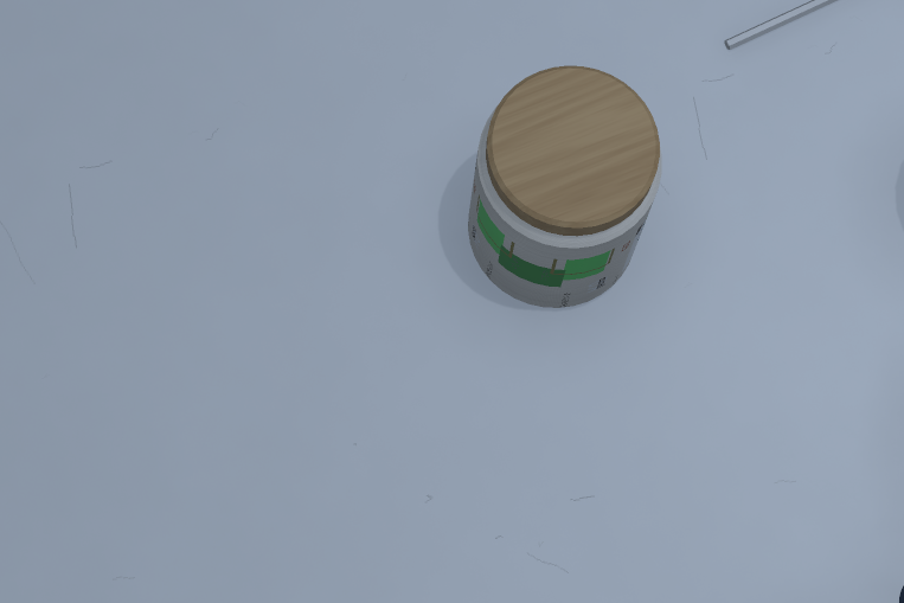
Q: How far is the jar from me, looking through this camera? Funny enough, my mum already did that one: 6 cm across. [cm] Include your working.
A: Actual size = 6.0 cm (from the question)
Edge pixels: (477, 153), (646, 218)
Size in the image = √((646 - 477)² + (218 - 153)²) = 181 px
Focal length ≈ 2240 px
Distance from the camera = focal length × actual size / size in the image = 2240 × 6.0 / 181 = 74.3 cm
